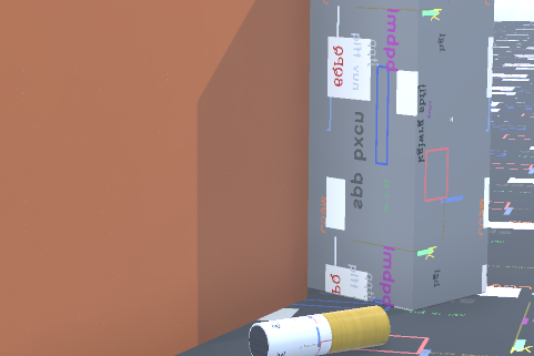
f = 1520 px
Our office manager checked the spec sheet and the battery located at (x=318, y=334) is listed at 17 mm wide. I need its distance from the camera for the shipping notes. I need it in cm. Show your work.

Physical size = 1.7 cm (your figure)
Opposite edges: (316, 315), (322, 353)
Apparent size = √((322 - 316)² + (353 - 315)²) = 38 px
Depth = focal length · physical size / apparent size = 1520 · 1.7 / 38 = 68.0 cm
